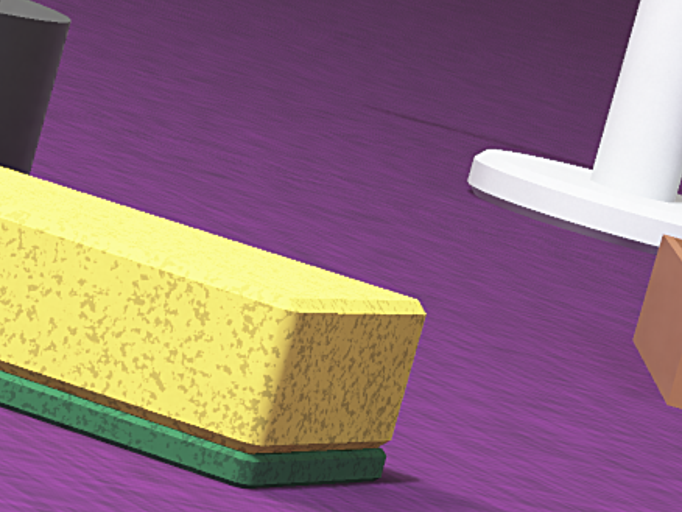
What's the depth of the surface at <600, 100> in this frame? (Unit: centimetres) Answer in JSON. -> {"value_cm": 240.9}
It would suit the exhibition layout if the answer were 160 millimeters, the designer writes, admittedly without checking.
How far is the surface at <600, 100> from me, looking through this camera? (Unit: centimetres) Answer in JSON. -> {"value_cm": 240.9}
